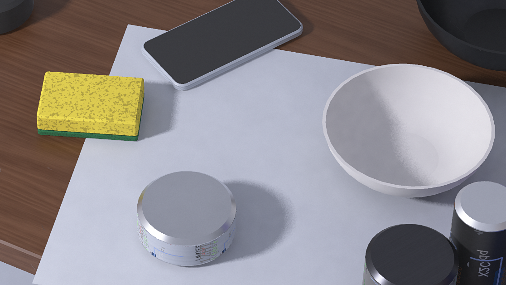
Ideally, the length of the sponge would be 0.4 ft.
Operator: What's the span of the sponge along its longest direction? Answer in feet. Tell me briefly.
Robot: 0.3 ft end to end.
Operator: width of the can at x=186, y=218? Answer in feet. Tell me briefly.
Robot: 0.3 ft
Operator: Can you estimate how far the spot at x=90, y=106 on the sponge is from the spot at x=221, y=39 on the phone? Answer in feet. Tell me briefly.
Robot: My estimate is 0.5 ft.
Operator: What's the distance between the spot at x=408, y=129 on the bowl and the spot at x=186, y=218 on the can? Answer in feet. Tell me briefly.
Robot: Around 0.8 ft, point to point.
